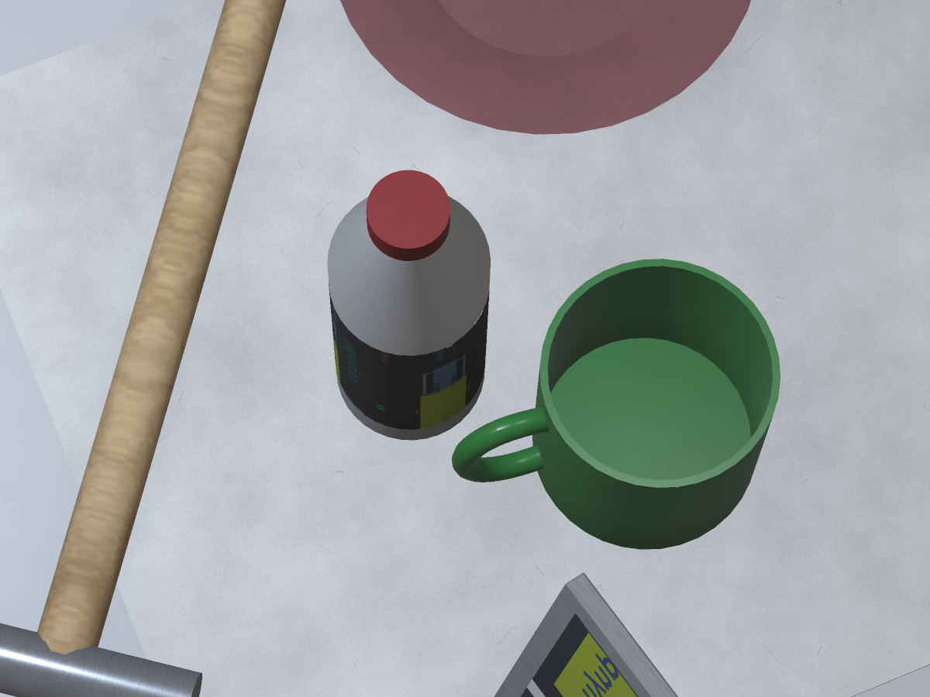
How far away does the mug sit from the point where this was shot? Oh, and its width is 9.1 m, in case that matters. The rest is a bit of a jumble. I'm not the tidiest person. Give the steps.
9.1 m can't be right, so I'll go by the picture.
True size ≈ 9.1 cm
Edges: (541, 354), (759, 451)
Size in the image = sqrt((759 - 541)^2 + (451 - 354)^2) = 239 px
Focal length ≈ 3250 px
Distance from the camera = focal length * true size / size in the image = 3250 * 9.1 / 239 = 123.7 cm
